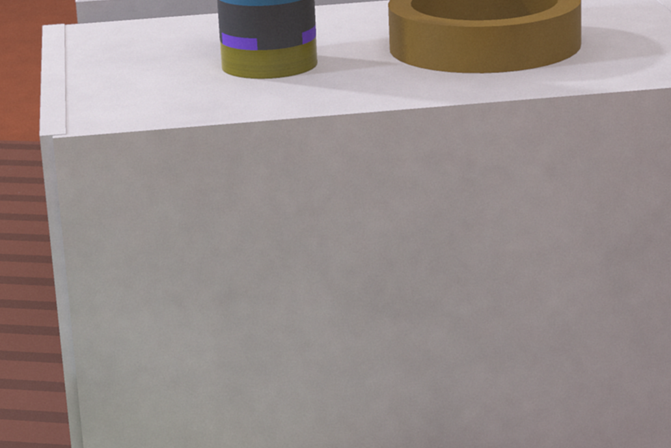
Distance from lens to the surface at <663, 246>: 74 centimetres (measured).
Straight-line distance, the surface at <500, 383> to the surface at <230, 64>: 16 centimetres.
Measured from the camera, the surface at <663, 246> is 74 centimetres away.
